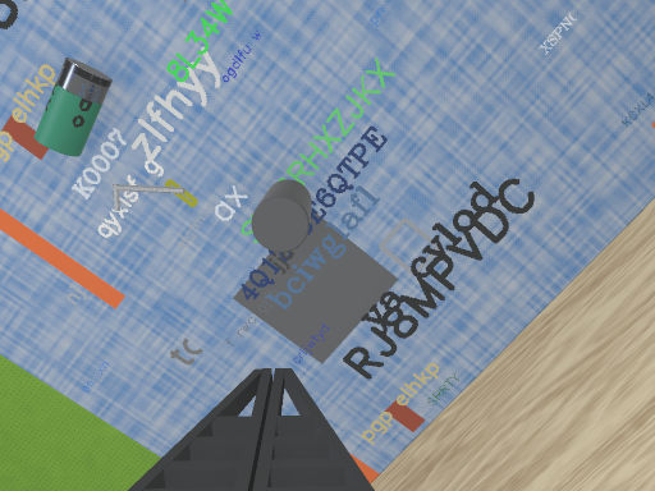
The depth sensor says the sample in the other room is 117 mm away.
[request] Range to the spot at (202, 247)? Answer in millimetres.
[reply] 324
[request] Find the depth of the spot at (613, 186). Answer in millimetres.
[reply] 317
